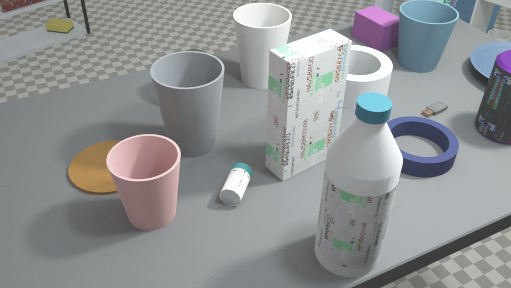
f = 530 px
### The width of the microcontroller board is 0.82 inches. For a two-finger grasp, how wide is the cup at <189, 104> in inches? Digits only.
3.1

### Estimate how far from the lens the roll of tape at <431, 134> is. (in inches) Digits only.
28.4

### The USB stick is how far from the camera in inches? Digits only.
30.6

